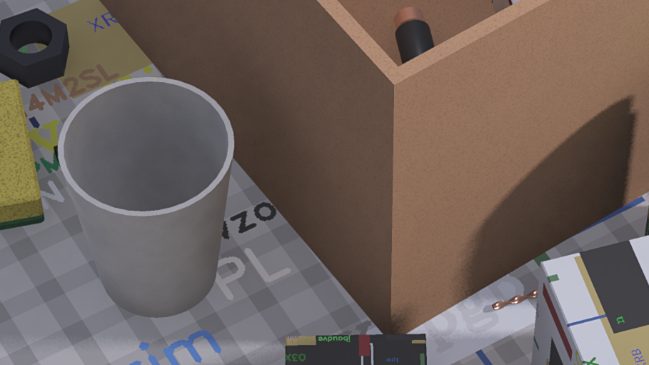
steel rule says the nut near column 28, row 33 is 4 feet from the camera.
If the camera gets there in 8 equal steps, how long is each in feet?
0.5 feet
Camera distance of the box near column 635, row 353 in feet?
3.4 feet
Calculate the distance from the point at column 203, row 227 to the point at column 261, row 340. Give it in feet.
0.2 feet
